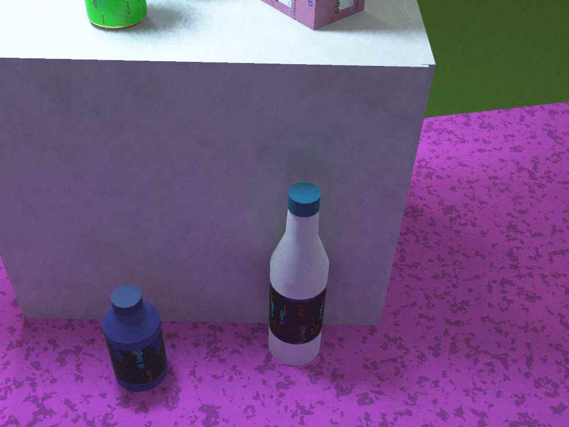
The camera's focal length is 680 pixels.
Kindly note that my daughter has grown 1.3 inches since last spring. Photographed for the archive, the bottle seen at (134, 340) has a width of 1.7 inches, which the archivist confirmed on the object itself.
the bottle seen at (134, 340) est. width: 1.7 inches
